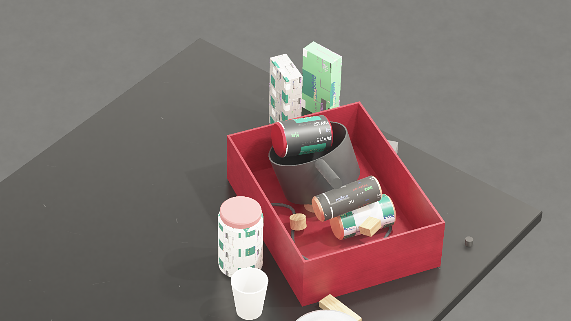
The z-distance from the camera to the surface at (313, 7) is 5.68 meters.
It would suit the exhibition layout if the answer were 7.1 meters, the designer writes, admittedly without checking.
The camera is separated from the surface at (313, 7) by 5.68 meters.
